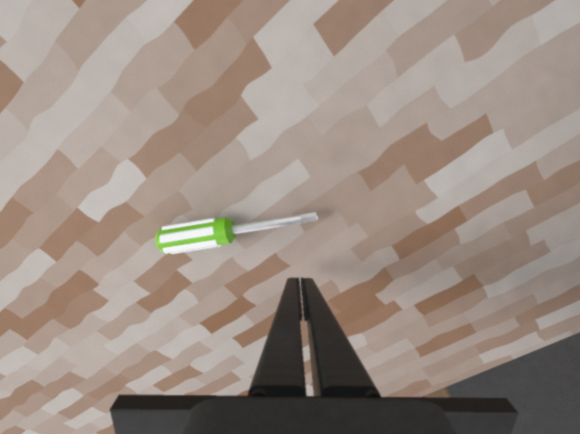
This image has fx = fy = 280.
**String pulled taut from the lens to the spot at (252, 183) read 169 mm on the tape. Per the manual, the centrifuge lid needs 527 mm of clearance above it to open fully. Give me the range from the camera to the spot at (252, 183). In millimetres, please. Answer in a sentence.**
The range from the camera to the spot at (252, 183) is 169 mm.

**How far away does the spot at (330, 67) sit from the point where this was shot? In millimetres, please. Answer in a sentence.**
The distance from the camera to the spot at (330, 67) is 142 mm.

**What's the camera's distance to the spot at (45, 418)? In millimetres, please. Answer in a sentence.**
The distance from the camera to the spot at (45, 418) is 275 mm.

